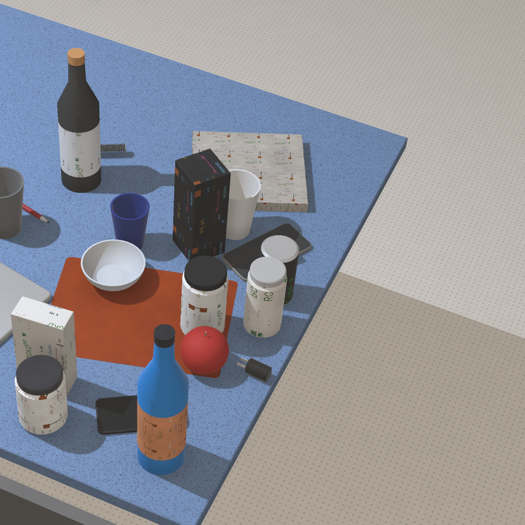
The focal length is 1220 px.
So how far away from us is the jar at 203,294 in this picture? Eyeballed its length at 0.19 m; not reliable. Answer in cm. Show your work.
Actual size ≈ 12.0 cm
Endpoints: (203, 325), (206, 255)
Size in the image = sqrt((206 - 203)^2 + (325 - 255)^2) = 70 px
Depth = focal length * actual size / size in the image = 1220 * 12.0 / 70 = 209.1 cm
